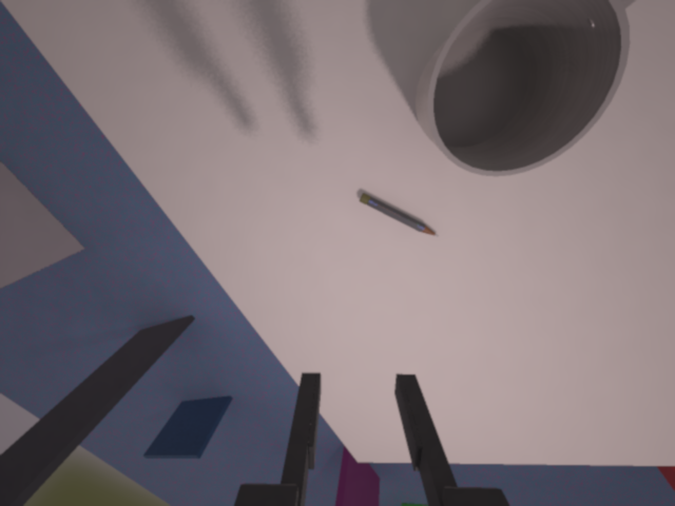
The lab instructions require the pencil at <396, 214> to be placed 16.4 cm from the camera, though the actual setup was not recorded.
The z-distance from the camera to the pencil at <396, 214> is 27.2 cm.
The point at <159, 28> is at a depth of 23.7 cm.
